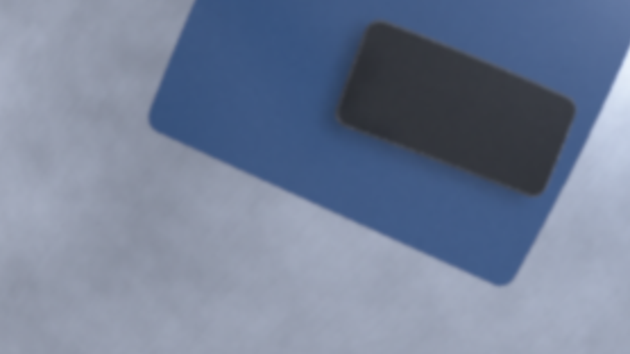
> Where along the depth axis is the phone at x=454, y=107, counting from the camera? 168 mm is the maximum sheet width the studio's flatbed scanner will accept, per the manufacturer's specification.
362 mm
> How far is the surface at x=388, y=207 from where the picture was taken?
385 mm
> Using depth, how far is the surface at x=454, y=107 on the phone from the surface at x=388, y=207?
81 mm
